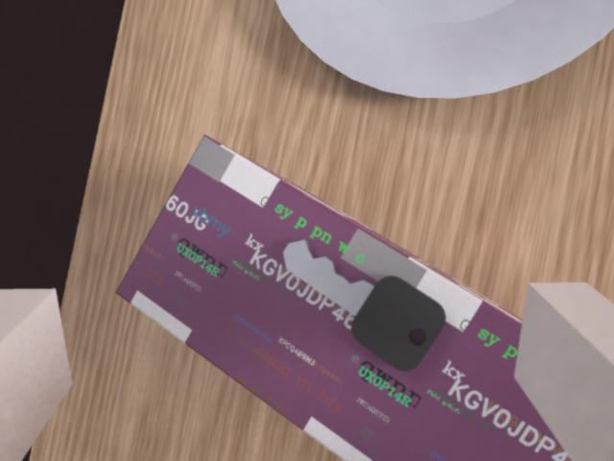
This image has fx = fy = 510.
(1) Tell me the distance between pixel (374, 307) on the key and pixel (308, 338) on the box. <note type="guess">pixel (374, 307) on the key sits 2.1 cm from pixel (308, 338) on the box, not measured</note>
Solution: roughly 1.9 cm
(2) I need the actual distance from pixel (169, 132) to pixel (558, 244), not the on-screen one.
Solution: roughly 18.1 cm
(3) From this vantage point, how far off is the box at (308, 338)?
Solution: roughly 12.6 cm
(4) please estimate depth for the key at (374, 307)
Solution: roughly 12 cm
